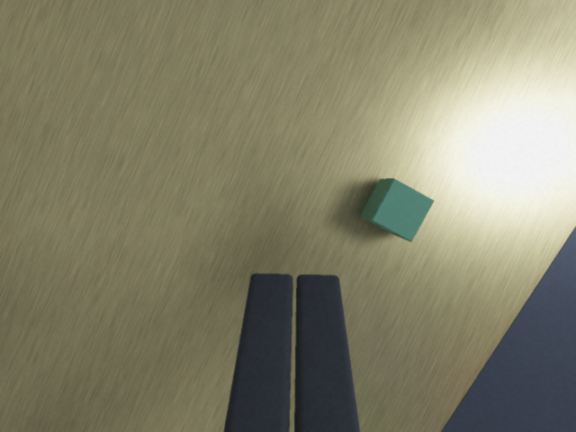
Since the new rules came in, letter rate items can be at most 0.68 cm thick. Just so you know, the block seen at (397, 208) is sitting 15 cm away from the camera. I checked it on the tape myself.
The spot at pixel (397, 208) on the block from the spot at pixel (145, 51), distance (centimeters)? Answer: I get 12.1 centimeters.
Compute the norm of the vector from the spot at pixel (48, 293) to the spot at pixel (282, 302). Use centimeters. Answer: It comes to 13.4 centimeters.
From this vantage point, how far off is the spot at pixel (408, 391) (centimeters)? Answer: 17.7 centimeters from the camera.
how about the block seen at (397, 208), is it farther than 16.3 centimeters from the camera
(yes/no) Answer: no
